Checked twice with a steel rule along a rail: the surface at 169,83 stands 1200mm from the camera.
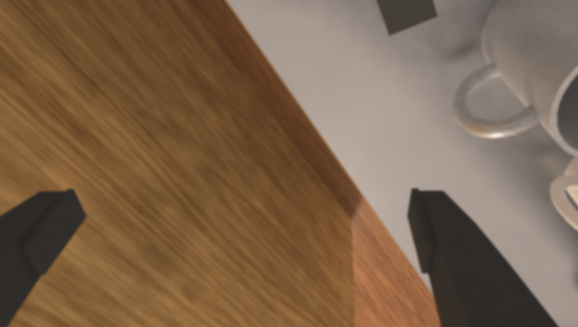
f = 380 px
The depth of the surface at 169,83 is 1200mm.
